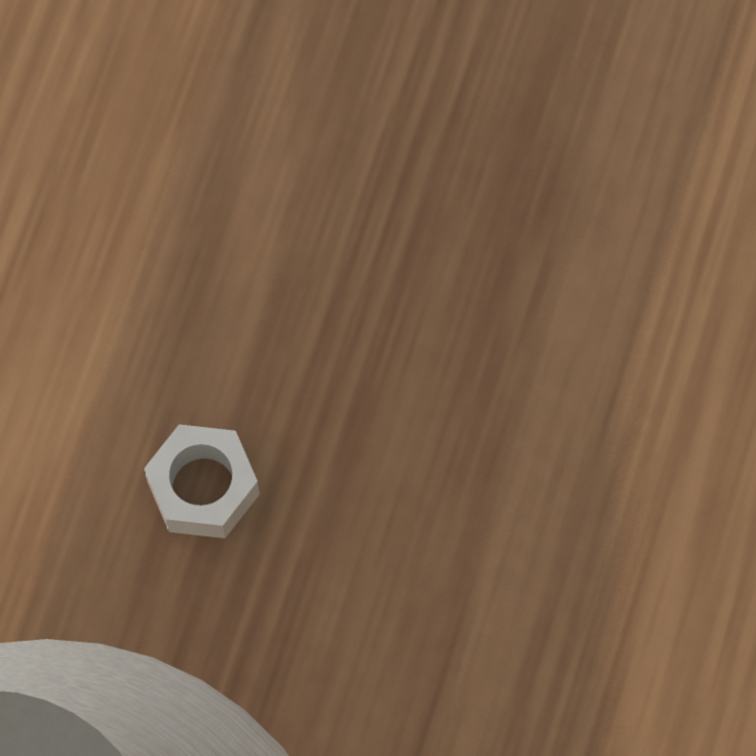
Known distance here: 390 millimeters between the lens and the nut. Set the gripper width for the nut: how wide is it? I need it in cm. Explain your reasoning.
Depth = 39.0 cm (from the question)
Edge pixels: (155, 501), (248, 461)
Size in the image = sqrt((248 - 155)^2 + (501 - 461)^2) = 101 px
Focal length: about 3750 px
Physical size = depth * size in the image / focal length = 39.0 * 101 / 3750 = 1.1 cm
